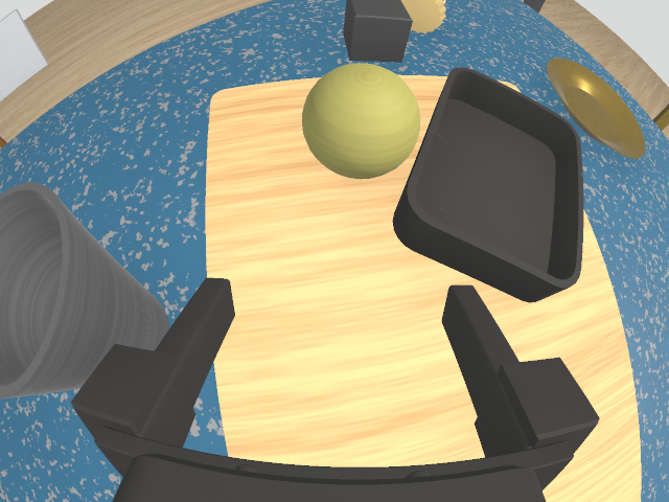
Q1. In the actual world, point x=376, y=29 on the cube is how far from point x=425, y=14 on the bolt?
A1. 82 mm

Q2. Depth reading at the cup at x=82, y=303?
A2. 76 mm

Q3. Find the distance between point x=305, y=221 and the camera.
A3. 188 mm

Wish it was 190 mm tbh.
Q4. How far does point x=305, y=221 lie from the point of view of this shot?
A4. 188 mm

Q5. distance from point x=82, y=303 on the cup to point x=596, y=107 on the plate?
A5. 446 mm

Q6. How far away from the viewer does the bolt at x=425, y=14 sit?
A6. 250 mm

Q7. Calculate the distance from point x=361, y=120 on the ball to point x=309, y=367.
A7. 122 mm

